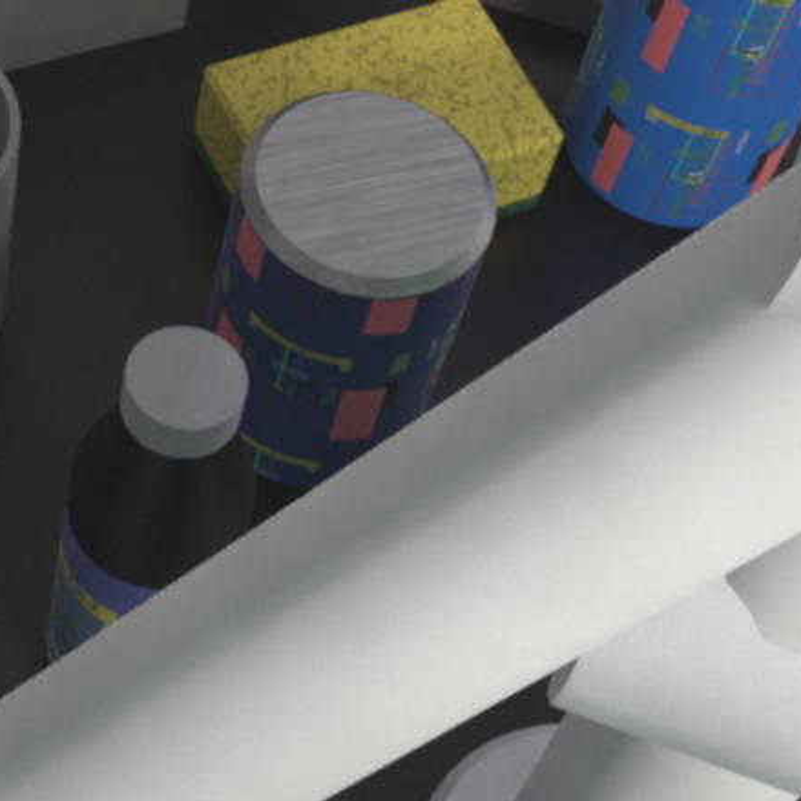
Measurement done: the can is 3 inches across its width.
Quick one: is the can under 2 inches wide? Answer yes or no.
no

